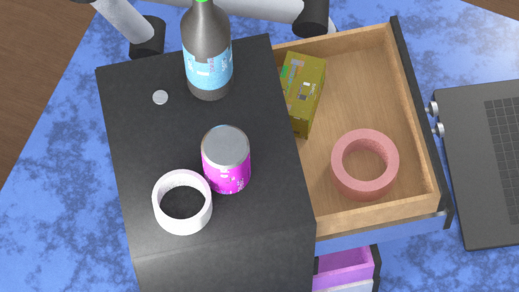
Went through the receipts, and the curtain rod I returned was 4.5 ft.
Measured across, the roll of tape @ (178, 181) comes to 0.3 ft.
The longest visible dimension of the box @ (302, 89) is 0.4 ft.
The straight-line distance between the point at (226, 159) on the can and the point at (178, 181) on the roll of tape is 0.4 ft.
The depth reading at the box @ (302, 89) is 7.6 ft.
